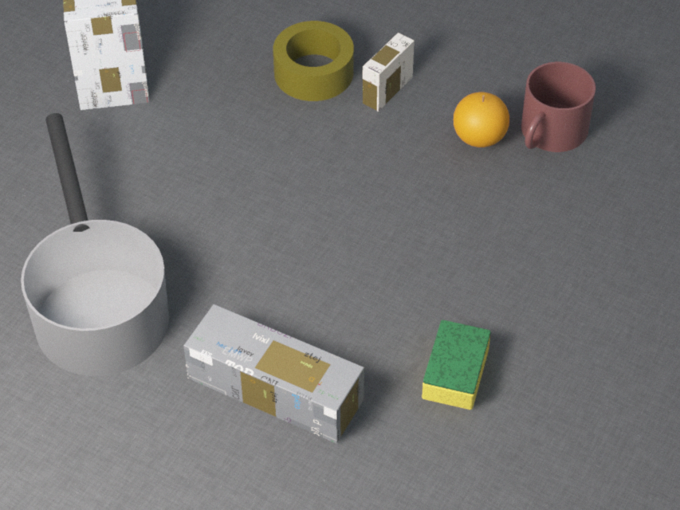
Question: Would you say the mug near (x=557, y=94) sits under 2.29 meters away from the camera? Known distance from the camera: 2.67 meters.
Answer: no

